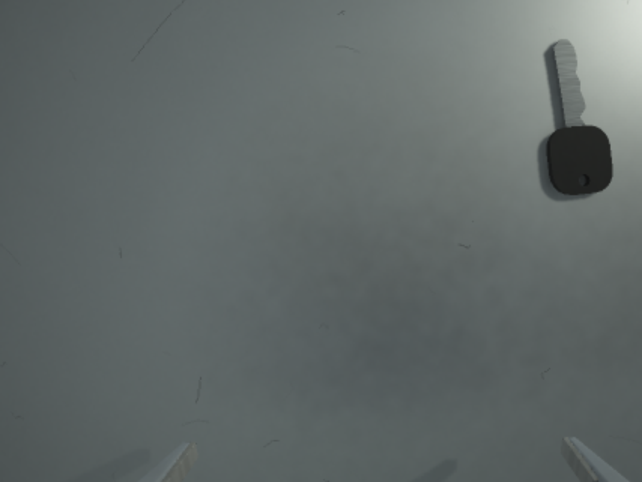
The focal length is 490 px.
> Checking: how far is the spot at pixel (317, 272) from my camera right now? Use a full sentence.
The scene depth at the spot at pixel (317, 272) is 155 mm.
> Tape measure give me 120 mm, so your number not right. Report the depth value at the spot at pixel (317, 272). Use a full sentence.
The depth of the spot at pixel (317, 272) is 120 mm.
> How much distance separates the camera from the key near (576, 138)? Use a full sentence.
The camera is separated from the key near (576, 138) by 107 mm.
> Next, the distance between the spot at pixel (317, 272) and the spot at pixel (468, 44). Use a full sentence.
The 3D distance between the spot at pixel (317, 272) and the spot at pixel (468, 44) comes to 68 mm.
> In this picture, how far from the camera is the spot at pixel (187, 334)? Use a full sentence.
The spot at pixel (187, 334) has a depth from the camera of 126 mm.
